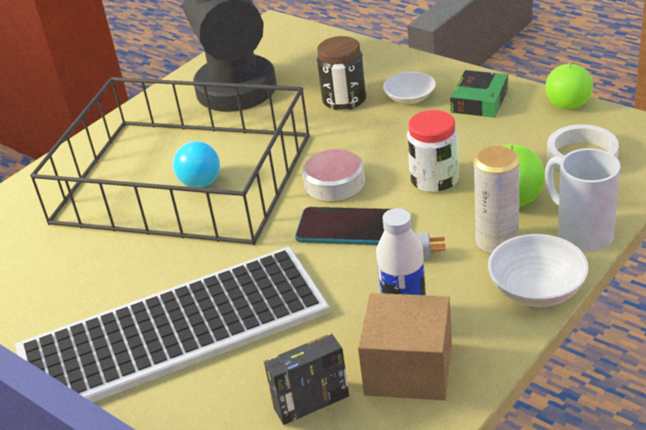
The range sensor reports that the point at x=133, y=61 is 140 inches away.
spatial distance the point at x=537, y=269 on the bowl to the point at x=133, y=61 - 101 inches.
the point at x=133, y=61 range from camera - 140 inches.
